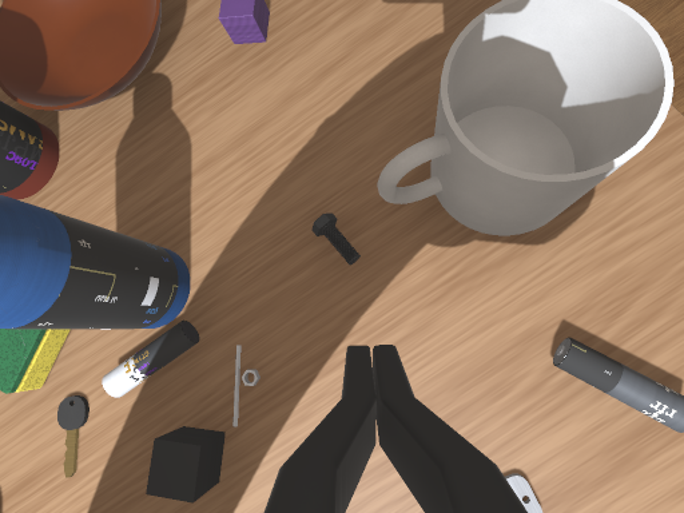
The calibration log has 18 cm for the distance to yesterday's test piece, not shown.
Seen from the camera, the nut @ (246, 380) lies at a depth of 25 cm.
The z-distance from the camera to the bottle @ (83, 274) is 18 cm.
